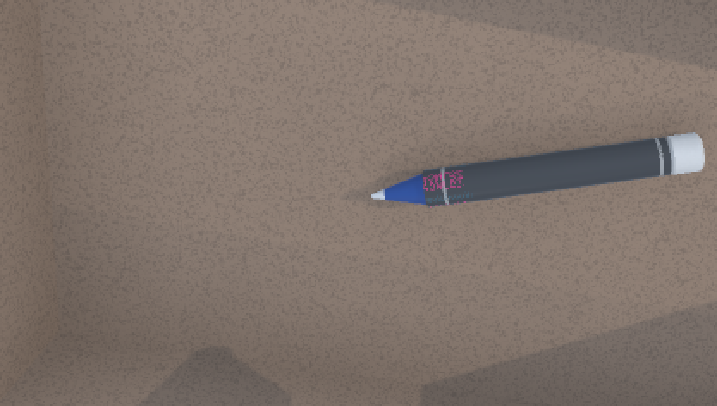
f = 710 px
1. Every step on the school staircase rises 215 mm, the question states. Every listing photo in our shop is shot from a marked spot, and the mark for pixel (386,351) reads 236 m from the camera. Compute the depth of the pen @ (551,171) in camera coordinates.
186 mm
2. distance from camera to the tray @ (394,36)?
186 mm
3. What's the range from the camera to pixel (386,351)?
About 236 mm, going by the photo. Is 236 m a typo?
